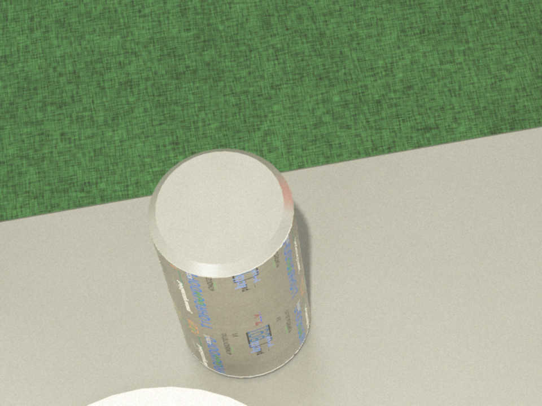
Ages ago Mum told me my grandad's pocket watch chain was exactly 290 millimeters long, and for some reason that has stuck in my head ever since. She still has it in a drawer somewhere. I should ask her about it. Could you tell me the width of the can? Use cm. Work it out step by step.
Distance from the camera ≈ 71.6 cm
Edge pixels: (164, 276), (300, 249)
Apparent size = √((300 - 164)² + (276 - 249)²) = 139 px
Focal length ≈ 1550 px
Actual size = distance from the camera × apparent size / focal length = 71.6 × 139 / 1550 = 6.4 cm
